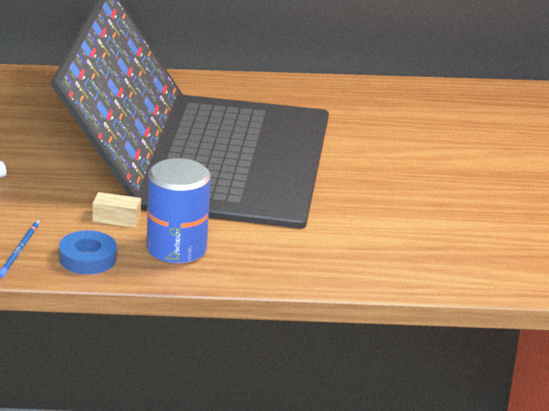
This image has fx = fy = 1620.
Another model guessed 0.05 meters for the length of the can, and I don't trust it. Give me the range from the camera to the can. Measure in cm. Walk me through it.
Physical span: about 12.7 cm
Edge pixels: (175, 264), (180, 158)
Apparent span = sqrt((180 - 175)^2 + (264 - 158)^2) = 106 px
Depth = focal length * physical span / apparent span = 1620 * 12.7 / 106 = 194.1 cm
